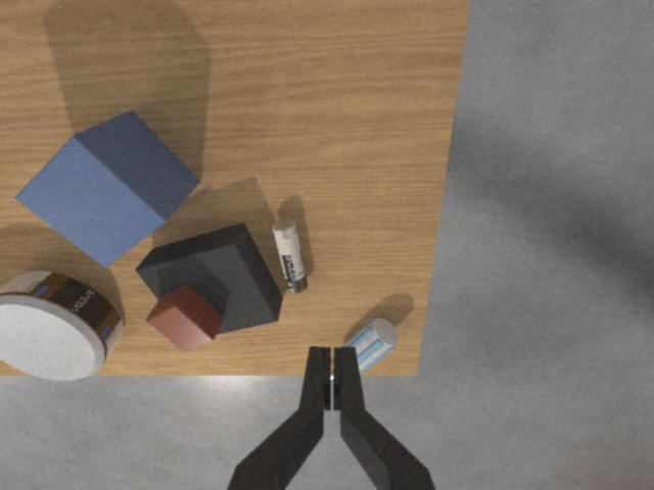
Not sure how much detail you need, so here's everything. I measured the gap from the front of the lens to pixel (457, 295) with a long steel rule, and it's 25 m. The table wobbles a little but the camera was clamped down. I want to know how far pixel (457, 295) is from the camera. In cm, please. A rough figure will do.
It looks closer to 25 cm, so I'd double-check that 25 m.

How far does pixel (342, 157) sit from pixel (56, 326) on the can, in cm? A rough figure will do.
22 cm

